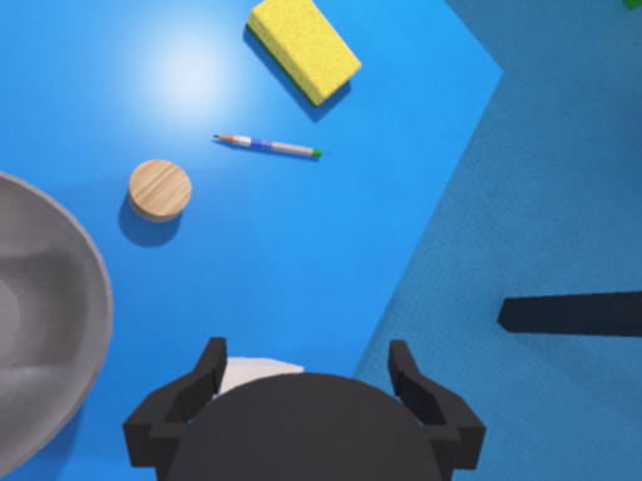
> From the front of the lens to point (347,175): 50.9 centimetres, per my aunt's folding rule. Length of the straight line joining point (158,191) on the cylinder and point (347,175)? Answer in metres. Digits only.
0.235
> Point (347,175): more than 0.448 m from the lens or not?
yes
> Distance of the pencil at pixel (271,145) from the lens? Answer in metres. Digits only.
0.454
